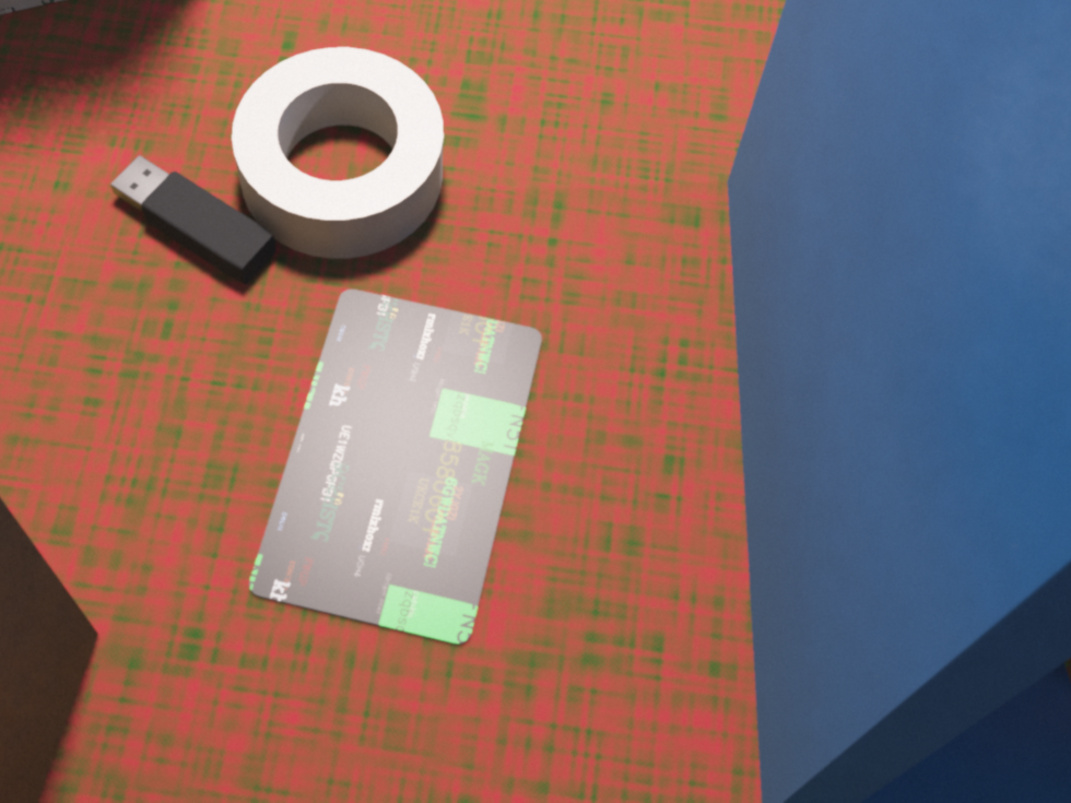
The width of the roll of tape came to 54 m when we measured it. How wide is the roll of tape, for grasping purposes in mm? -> It looks closer to 54 mm, so I'd double-check that 54 m.
